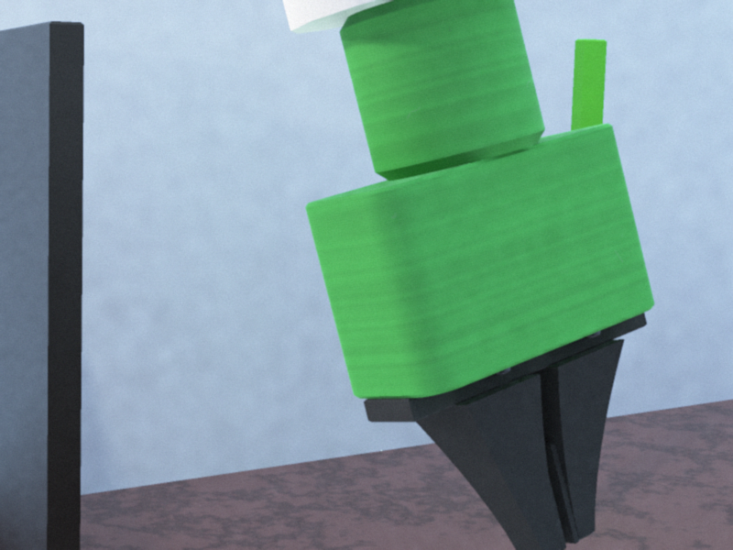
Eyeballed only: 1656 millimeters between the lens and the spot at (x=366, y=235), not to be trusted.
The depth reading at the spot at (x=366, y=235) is 372 millimeters.
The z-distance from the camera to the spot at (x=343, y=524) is 3320 millimeters.
